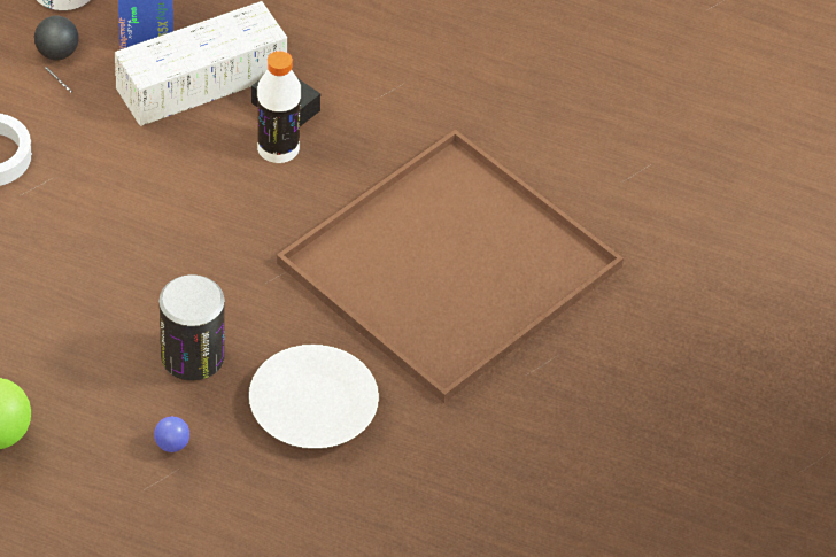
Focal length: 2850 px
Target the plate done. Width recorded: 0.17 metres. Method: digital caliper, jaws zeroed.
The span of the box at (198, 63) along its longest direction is 0.25 metres.
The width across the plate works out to 0.17 metres.
